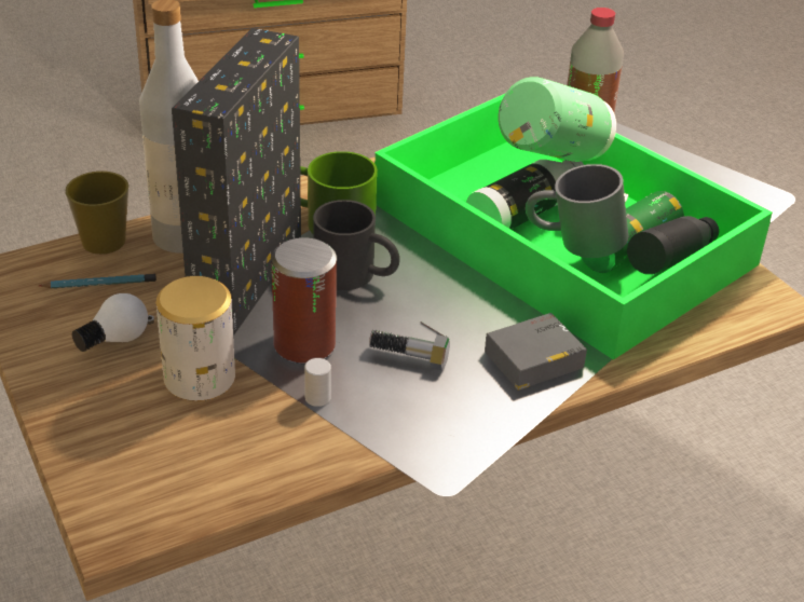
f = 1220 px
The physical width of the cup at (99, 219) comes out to 6cm.
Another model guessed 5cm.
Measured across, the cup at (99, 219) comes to 6cm.
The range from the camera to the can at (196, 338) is 119cm.
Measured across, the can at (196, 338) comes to 7cm.
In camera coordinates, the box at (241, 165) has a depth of 124cm.
